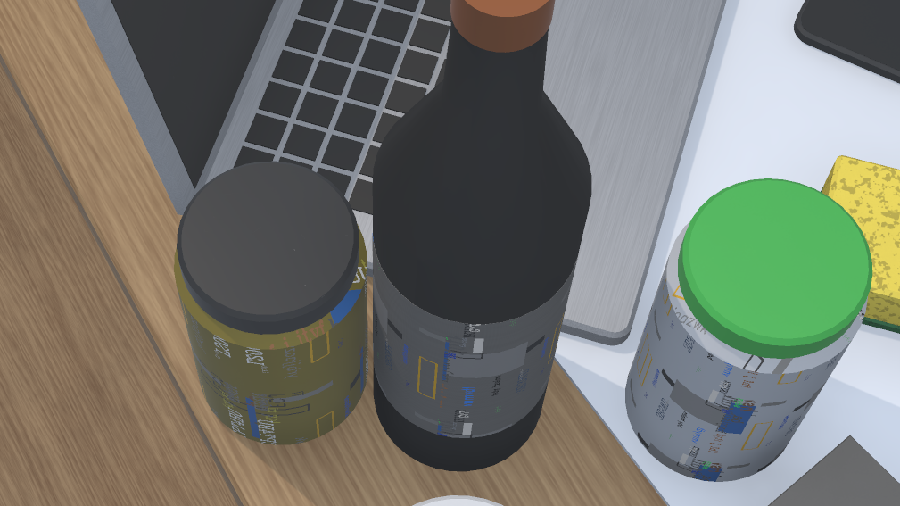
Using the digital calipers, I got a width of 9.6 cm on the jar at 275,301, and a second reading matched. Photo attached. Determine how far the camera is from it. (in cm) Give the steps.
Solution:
Physical span = 9.6 cm (given)
Edges: (181, 304), (367, 302)
Apparent span = sqrt((367 - 181)^2 + (304 - 302)^2) = 186 px
Focal length ≈ 1660 px
Distance from the camera = focal length * physical span / apparent span = 1660 * 9.6 / 186 = 85.7 cm
